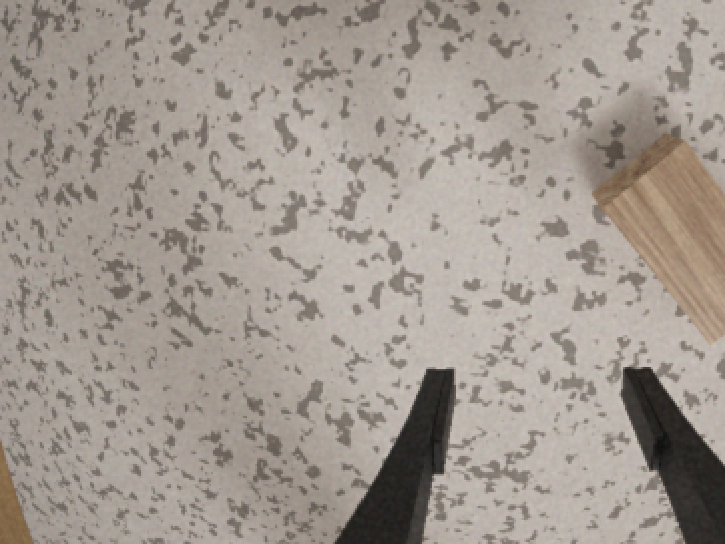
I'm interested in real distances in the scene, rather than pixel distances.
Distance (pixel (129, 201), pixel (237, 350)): 7.8 centimeters
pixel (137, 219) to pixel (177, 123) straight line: 4.7 centimeters
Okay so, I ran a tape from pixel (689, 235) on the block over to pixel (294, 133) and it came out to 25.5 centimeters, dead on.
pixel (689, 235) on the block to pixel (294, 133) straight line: 25.5 centimeters
